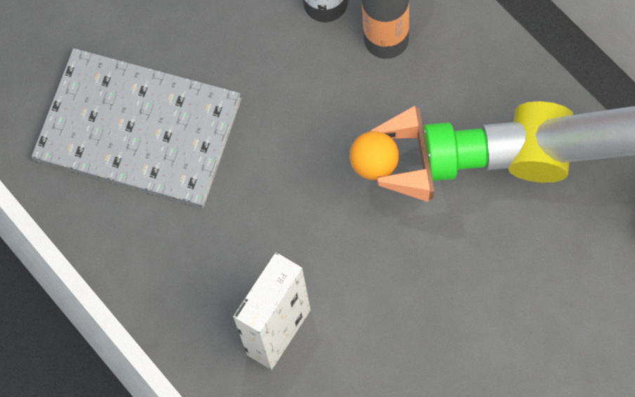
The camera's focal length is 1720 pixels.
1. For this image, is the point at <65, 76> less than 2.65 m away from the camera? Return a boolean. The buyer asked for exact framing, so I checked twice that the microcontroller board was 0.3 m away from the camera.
True
